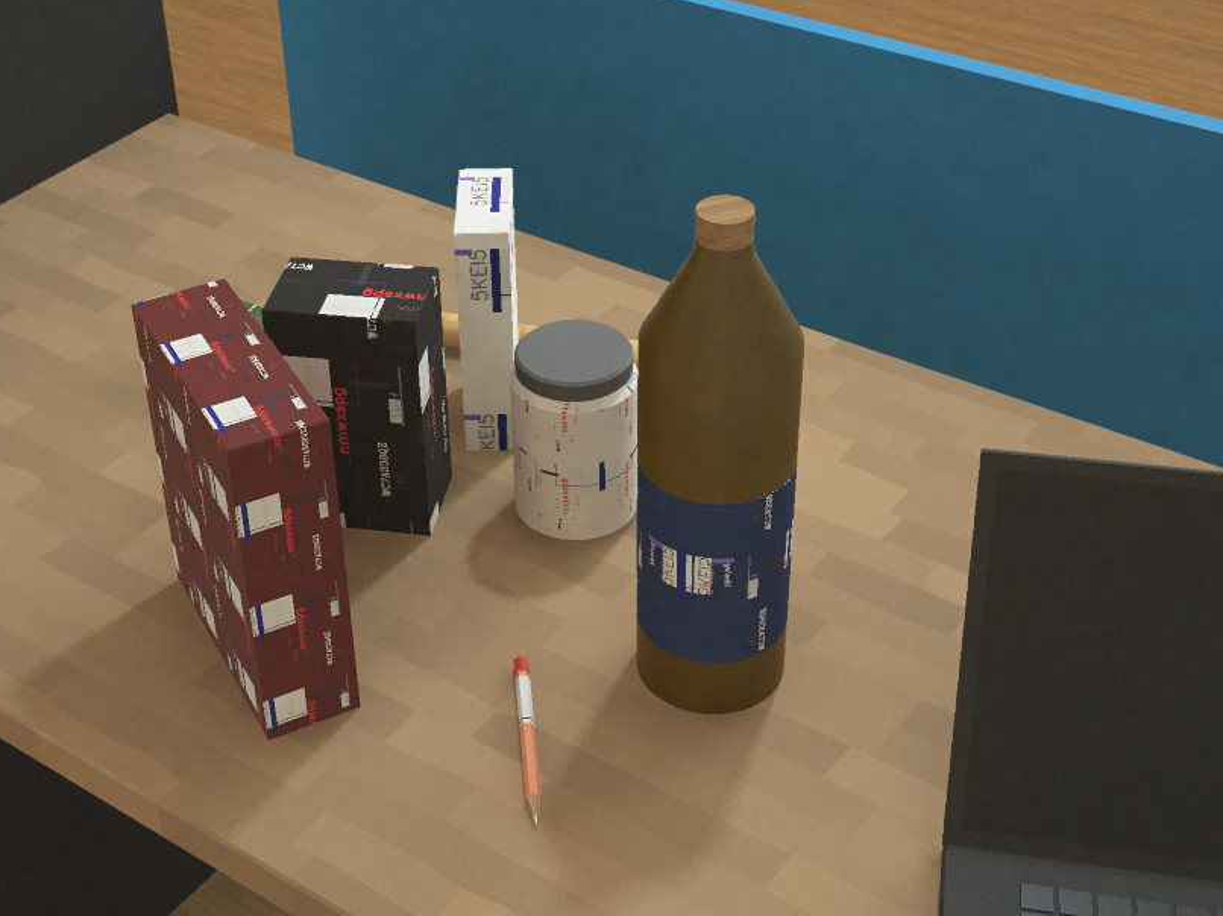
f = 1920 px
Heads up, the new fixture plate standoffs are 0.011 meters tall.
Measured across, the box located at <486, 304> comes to 0.039 meters.
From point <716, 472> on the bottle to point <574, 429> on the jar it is 0.189 meters.
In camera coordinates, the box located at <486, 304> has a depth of 1.263 meters.
